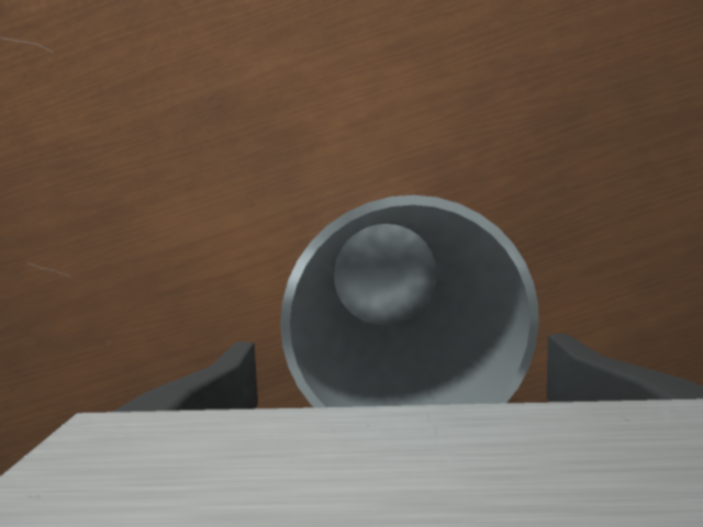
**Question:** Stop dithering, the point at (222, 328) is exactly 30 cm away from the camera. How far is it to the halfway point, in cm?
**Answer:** 15 cm

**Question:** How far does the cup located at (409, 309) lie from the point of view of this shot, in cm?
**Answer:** 30 cm

